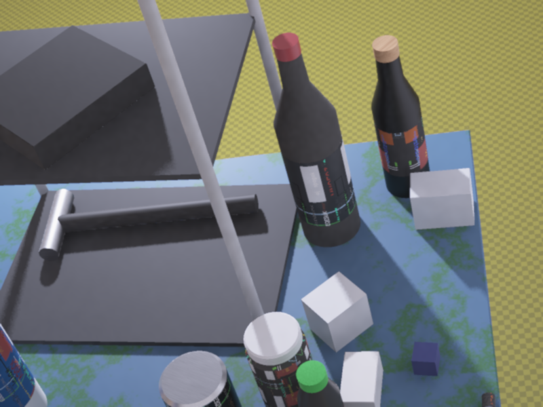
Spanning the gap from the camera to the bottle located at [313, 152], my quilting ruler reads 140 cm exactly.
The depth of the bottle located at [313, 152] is 140 cm.
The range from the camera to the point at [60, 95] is 129.6 cm.
